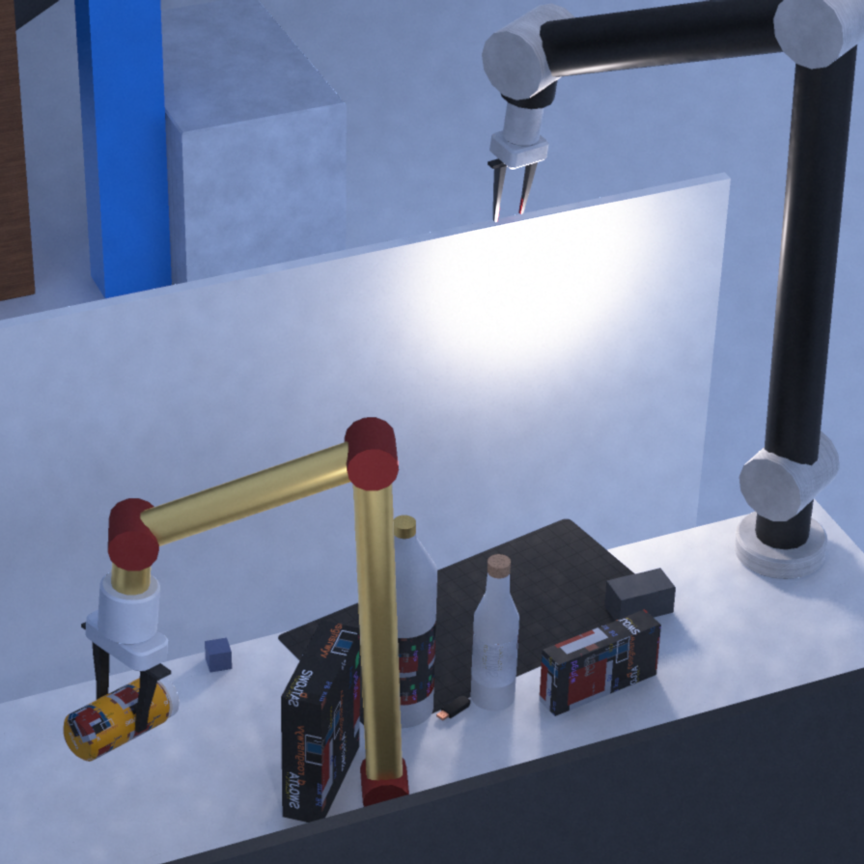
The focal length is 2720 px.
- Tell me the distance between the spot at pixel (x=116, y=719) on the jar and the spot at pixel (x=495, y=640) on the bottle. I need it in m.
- Approximately 0.59 m.
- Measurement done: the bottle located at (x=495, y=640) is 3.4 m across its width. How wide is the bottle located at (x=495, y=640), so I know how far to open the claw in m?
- About 0.06 m, going by the photo. Is 3.4 m a typo?
